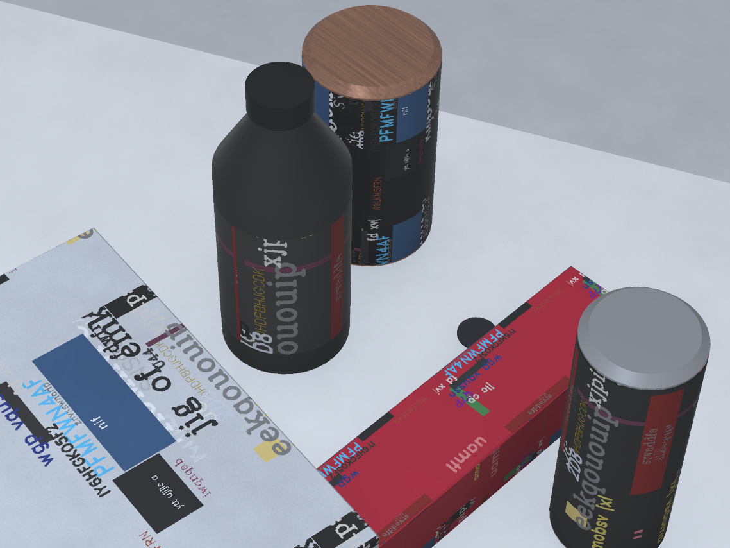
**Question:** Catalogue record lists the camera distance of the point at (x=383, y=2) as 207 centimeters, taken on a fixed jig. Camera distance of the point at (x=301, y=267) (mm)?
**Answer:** 830

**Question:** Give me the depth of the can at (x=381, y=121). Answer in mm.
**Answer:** 853

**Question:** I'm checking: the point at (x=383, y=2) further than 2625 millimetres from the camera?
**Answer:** no

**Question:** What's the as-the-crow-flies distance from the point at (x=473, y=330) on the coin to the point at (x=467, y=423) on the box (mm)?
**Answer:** 92

